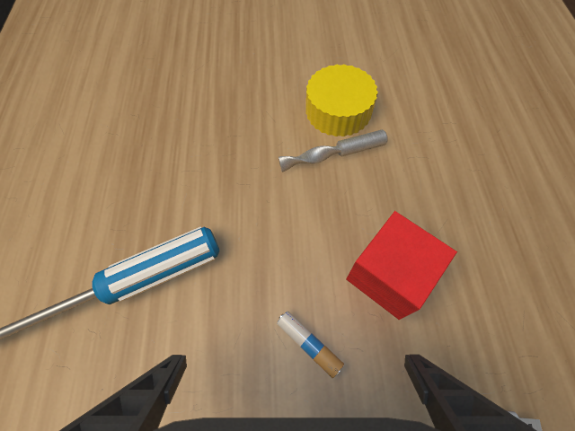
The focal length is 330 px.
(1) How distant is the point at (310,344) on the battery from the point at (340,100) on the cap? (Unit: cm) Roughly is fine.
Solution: 18
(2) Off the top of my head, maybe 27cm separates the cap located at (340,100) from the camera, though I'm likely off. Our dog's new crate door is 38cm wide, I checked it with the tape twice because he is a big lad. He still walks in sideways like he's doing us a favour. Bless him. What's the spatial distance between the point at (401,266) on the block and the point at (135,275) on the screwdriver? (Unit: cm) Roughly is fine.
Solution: 15
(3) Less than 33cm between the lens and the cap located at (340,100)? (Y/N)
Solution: Y.
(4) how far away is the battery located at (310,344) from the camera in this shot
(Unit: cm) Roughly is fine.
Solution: 19
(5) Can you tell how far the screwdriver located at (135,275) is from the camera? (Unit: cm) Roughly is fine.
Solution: 20
